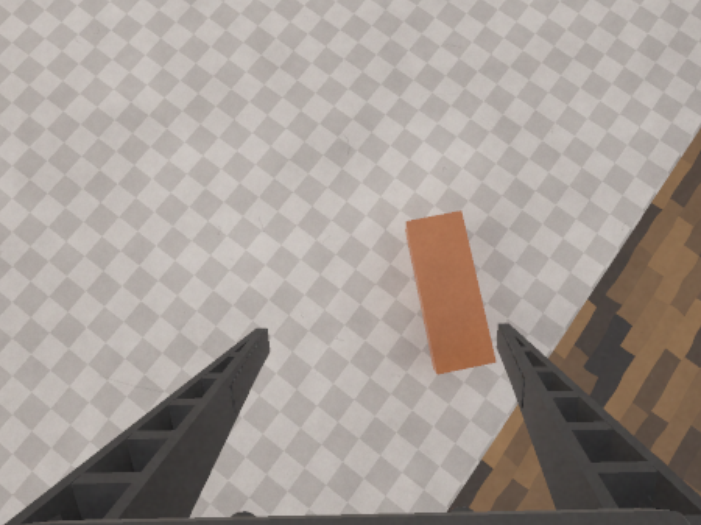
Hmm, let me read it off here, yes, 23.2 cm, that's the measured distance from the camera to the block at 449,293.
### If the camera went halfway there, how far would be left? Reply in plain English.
That would be 11.6 cm.

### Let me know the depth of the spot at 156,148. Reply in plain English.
Relative to the camera, the spot at 156,148 sits at a depth of 29.7 cm.

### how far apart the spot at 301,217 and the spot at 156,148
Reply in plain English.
Measured in 3D, the distance from the spot at 301,217 to the spot at 156,148 is 10.5 cm.

